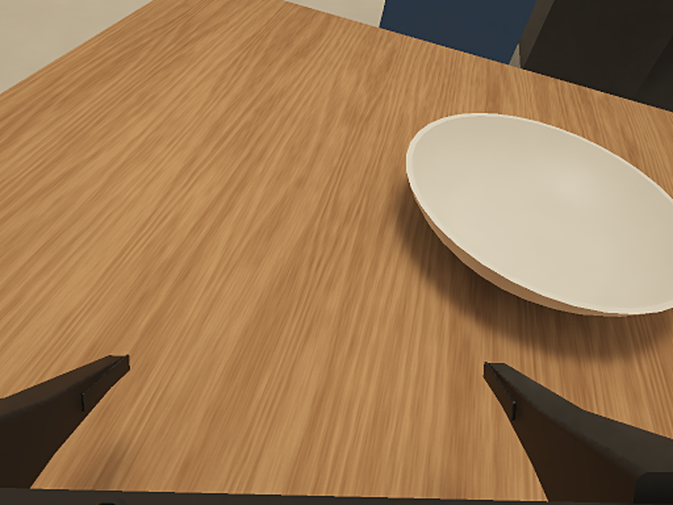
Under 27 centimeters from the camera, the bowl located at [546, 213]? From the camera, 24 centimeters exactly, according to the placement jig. Yes.
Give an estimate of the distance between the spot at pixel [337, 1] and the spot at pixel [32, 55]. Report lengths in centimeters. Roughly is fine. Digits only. 110
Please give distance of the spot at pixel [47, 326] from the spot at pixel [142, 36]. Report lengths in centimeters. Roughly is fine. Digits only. 21
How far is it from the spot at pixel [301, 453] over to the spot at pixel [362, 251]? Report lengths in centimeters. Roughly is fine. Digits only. 9
